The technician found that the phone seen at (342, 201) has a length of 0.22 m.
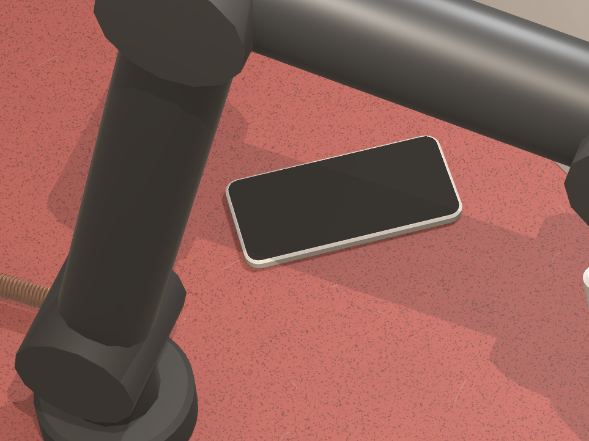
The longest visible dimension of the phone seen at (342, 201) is 0.22 m.
